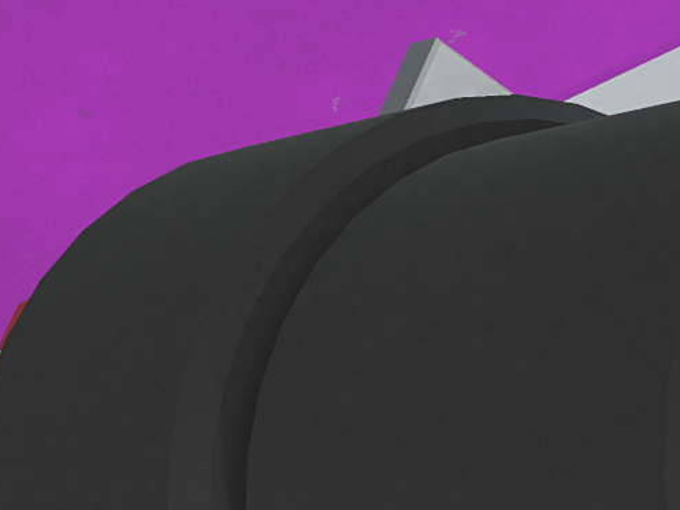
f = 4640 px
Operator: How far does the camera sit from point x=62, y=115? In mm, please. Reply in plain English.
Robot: I'd estimate 872 mm.
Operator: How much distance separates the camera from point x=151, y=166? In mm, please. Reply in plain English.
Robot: Somewhere near 867 mm.
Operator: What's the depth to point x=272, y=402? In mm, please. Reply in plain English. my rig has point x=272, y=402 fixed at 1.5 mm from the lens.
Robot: It looks closer to 421 mm, so I'd double-check that 1.5 mm.
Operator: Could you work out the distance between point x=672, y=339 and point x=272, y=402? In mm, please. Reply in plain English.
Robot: It's about 59 mm.
